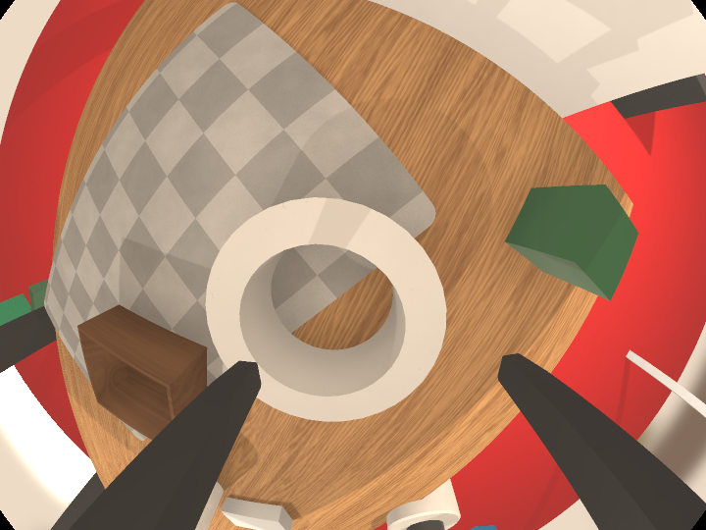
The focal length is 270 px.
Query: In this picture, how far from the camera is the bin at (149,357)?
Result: Roughly 0.135 m
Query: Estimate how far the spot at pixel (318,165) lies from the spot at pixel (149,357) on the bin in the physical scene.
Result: Roughly 0.167 m
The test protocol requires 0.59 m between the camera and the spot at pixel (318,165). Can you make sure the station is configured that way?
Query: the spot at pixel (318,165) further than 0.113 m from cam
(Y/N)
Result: Y
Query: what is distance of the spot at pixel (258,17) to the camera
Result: Roughly 0.123 m
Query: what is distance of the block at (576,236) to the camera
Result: Roughly 0.092 m
